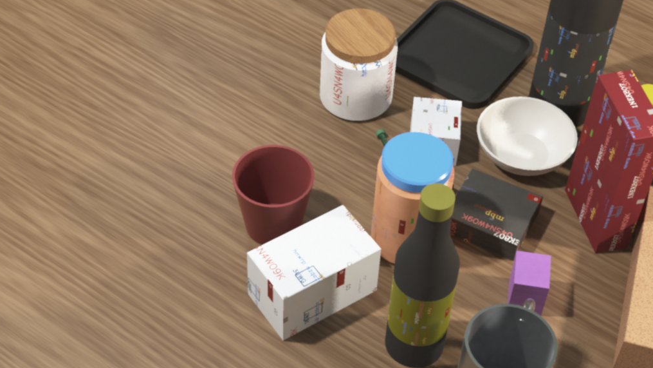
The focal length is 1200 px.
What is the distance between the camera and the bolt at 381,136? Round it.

Approx. 55 in

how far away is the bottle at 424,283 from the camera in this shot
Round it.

Approx. 43 in

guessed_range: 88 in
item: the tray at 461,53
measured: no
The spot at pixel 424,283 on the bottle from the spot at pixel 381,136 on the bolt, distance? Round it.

Approx. 13 in

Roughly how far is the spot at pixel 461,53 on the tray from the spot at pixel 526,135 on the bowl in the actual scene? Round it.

Approx. 6 in

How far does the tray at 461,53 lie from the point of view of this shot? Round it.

Approx. 59 in

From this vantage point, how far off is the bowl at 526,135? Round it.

Approx. 55 in

